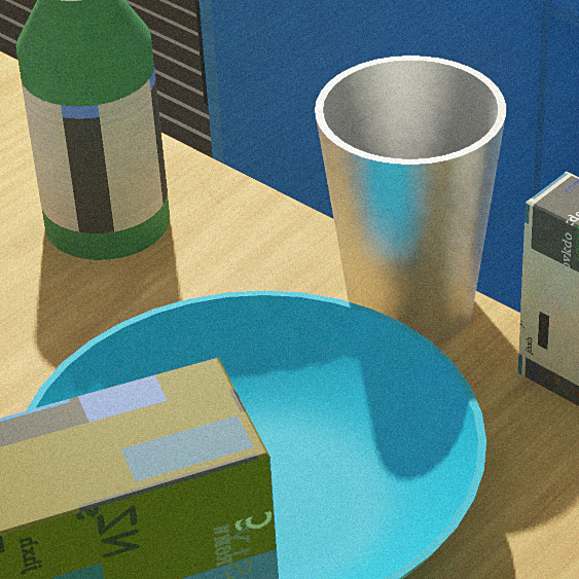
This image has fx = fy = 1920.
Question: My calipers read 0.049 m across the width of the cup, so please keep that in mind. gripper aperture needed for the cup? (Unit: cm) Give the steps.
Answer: Real size: about 4.9 cm, as given
Answer: 4.9 cm
